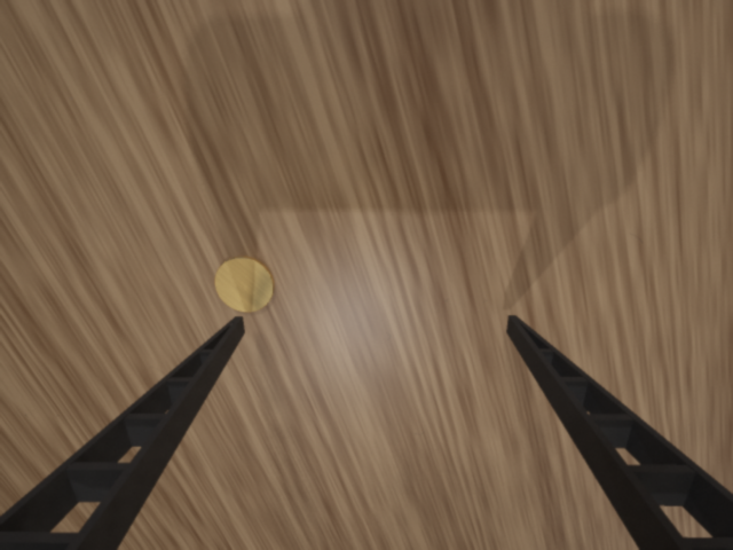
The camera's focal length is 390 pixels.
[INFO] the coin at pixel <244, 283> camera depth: 13.2 cm
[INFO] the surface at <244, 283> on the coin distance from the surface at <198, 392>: 4.5 cm
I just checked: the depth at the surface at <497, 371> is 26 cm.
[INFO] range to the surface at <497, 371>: 26 cm
